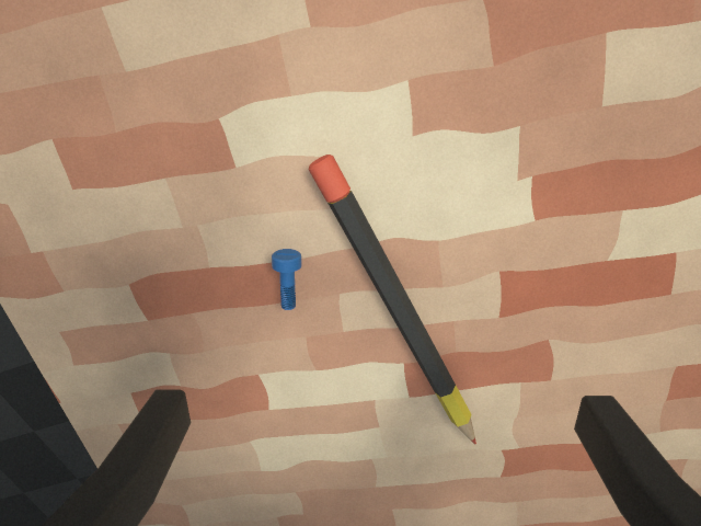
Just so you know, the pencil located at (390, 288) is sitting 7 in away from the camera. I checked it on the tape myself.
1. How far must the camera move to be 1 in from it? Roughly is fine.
6 in.
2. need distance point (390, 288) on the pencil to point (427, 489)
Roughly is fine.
Approx. 5 in.
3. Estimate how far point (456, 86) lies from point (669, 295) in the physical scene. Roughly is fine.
Approx. 5 in.
